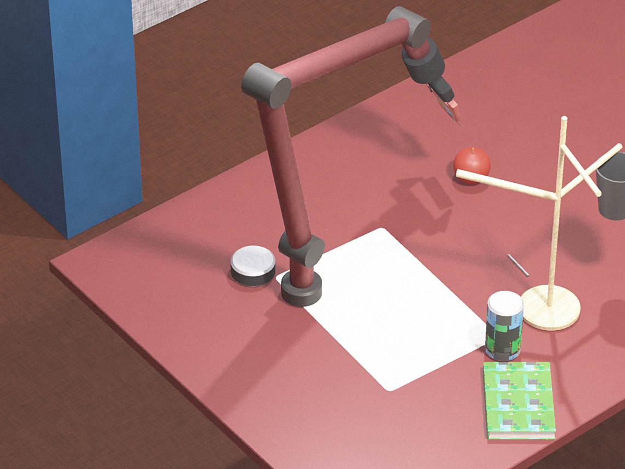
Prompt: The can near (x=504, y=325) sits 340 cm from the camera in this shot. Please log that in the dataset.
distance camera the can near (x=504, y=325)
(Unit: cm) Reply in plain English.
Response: The distance from the camera to the can near (x=504, y=325) is 340 cm.

